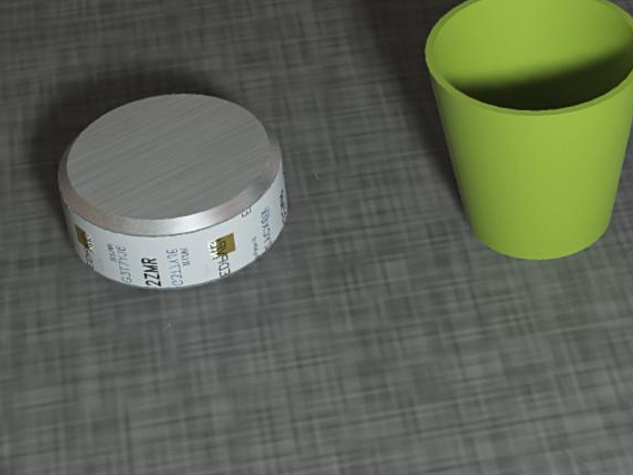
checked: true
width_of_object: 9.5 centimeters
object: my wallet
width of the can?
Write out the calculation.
Distance ~ 75.7 cm
Endpoints: (64, 210), (283, 173)
Size in the image = sqrt((283 - 64)**2 + (210 - 173)**2) = 222 px
Focal length ~ 2010 px
Physical size = distance * size in the image / focal length = 75.7 * 222 / 2010 = 8.4 cm
